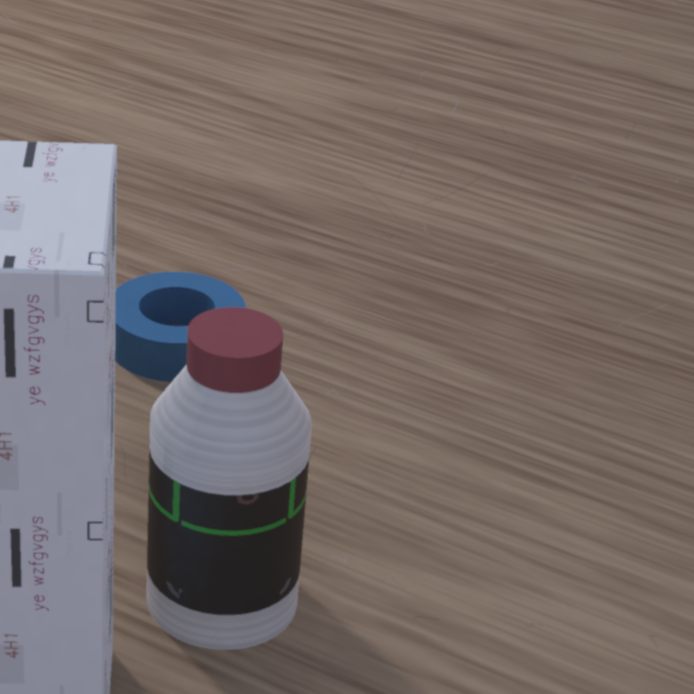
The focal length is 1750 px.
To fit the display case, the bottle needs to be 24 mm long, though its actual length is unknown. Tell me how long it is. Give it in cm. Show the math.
Depth: about 56.7 cm
Opposite edges: (220, 649), (236, 307)
Size in the image = sqrt((236 - 220)^2 + (649 - 307)^2) = 342 px
Real size = depth * size in the image / focal length = 56.7 * 342 / 1750 = 11.1 cm
